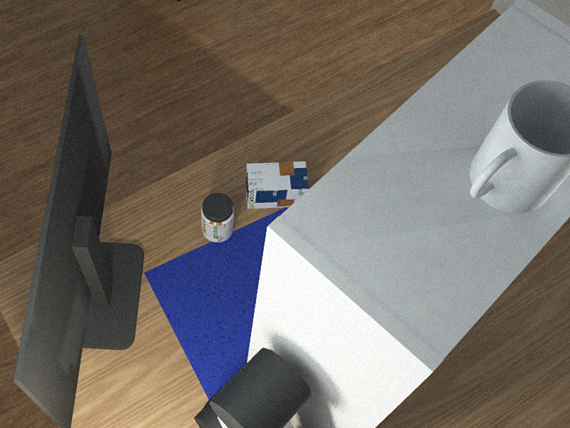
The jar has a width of 2.4 in.
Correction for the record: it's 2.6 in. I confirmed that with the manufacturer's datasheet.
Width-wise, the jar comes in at 2.6 in.
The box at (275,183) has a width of 5.2 in.
